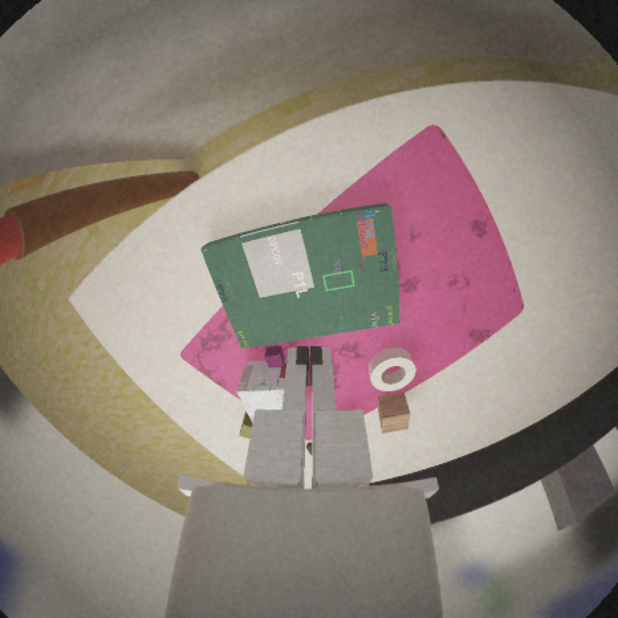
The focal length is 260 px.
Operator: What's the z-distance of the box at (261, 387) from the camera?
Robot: roughly 27 cm
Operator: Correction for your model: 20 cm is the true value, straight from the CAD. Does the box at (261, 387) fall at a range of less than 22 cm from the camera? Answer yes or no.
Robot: yes
